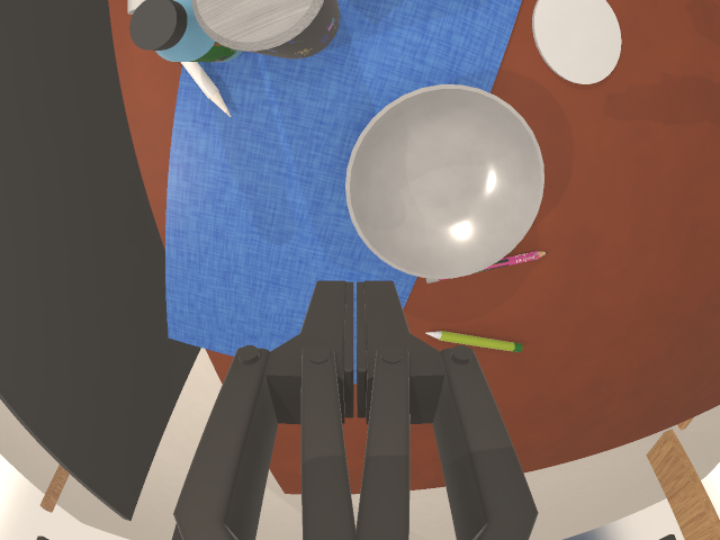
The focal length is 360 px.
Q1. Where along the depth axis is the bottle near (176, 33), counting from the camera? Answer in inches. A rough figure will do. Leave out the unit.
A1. 6

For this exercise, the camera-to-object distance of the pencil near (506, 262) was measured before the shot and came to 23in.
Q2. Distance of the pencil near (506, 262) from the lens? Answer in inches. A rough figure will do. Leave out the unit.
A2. 23

